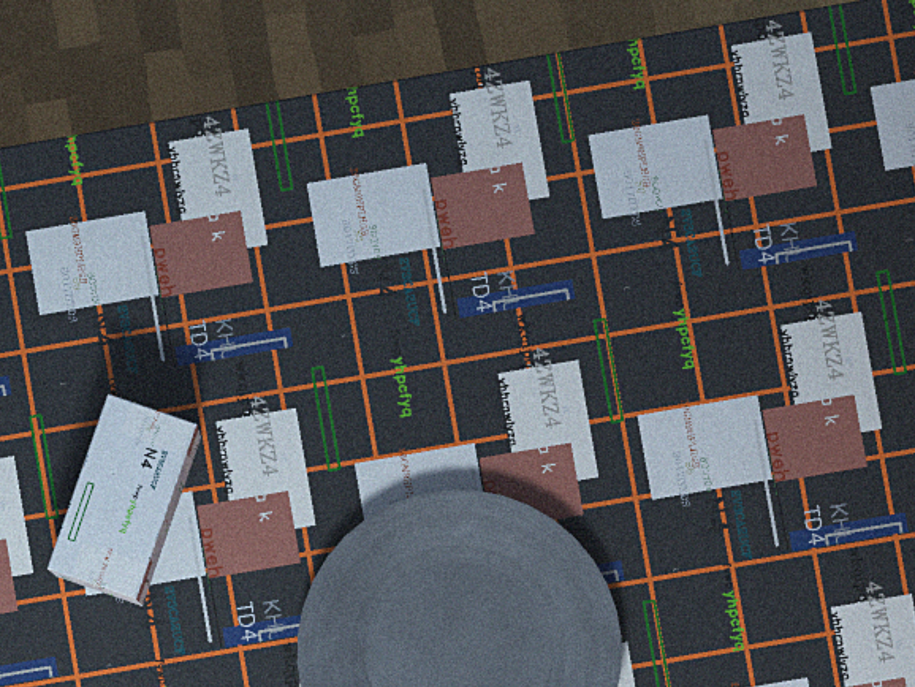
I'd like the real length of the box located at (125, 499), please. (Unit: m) 0.13 m.
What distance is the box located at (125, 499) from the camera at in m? 1.99 m.
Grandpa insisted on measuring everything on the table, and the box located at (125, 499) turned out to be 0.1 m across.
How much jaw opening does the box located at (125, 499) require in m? 0.1 m.
